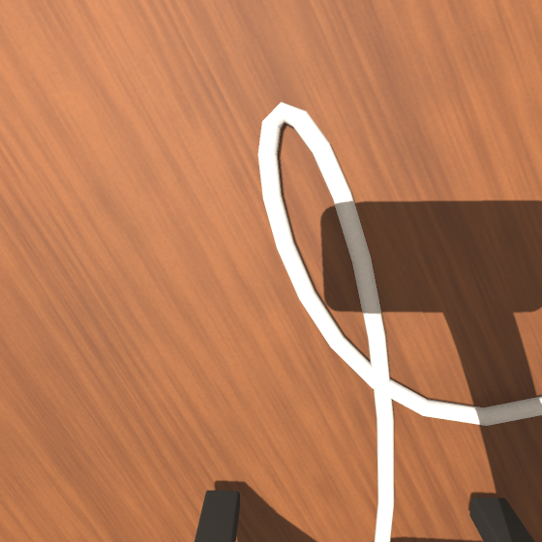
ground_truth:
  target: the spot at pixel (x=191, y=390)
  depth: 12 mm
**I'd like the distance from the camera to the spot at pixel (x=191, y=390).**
About 12.2 centimeters, going by the photo. Is 12 mm a typo?

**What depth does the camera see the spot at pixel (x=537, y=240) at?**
Roughly 10.5 centimeters

